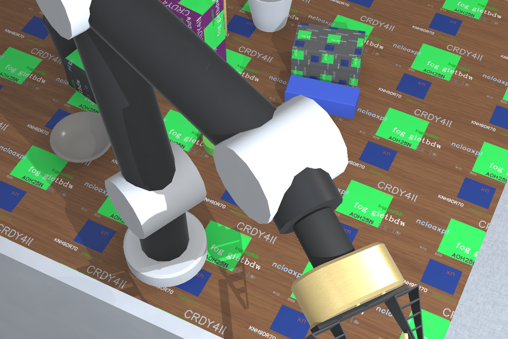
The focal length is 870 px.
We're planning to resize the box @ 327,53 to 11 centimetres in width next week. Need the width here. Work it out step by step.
Distance from the camera ≈ 150.0 cm
Edge pixels: (291, 48), (361, 58)
Apparent size = sqrt((361 - 291)^2 + (58 - 48)^2) = 71 px
True size = distance from the camera * apparent size / focal length = 150.0 * 71 / 870 = 12.2 cm
